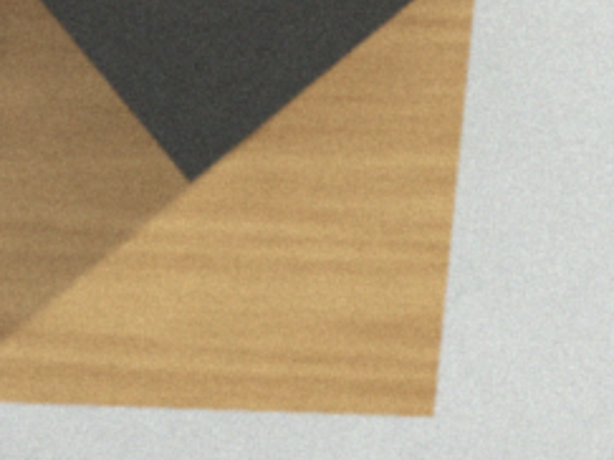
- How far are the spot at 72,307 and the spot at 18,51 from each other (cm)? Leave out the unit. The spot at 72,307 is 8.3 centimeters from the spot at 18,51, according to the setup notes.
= 8.3
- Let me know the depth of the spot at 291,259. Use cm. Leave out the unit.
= 27.1
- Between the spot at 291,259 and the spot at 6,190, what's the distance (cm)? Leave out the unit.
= 9.5
